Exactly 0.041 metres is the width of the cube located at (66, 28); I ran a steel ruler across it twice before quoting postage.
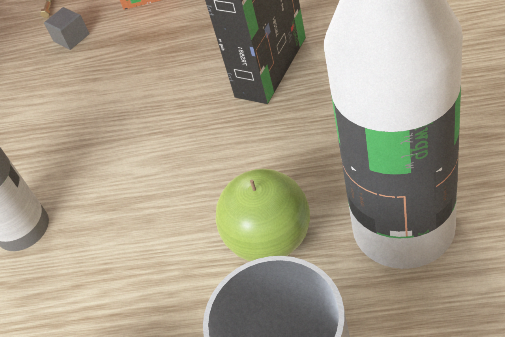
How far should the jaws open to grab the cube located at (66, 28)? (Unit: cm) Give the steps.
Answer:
Real size ≈ 4.1 cm (from the question)
Answer: 4.1 cm
